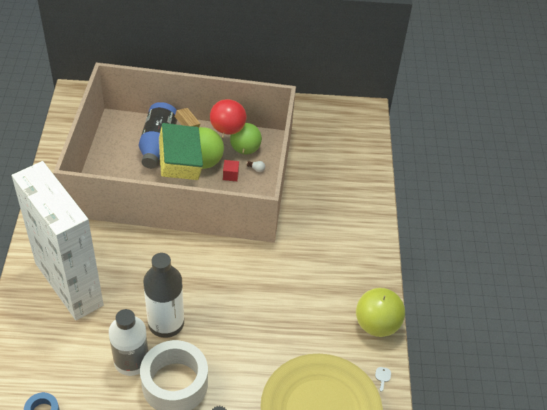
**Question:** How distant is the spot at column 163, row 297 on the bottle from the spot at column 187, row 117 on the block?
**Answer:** 0.42 m

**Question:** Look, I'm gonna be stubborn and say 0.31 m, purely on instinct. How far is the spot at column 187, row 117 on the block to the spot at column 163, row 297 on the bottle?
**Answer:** 0.42 m

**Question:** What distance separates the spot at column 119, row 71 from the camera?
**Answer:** 1.72 m

